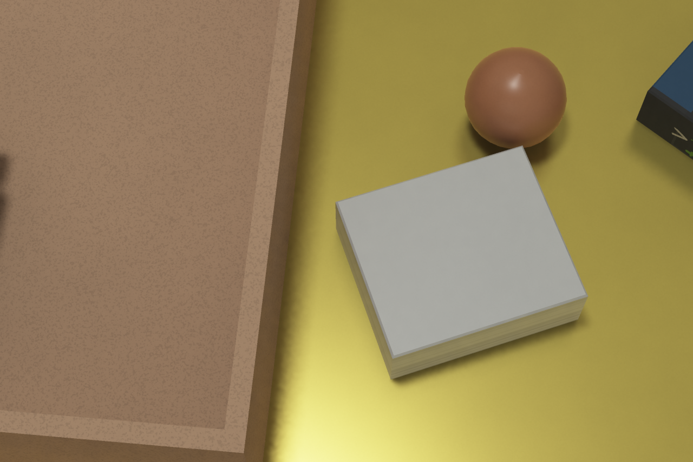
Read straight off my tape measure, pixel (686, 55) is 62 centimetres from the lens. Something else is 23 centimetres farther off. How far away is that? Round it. 85 centimetres
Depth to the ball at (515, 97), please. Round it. 59 centimetres
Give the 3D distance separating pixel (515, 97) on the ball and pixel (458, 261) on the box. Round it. 8 centimetres
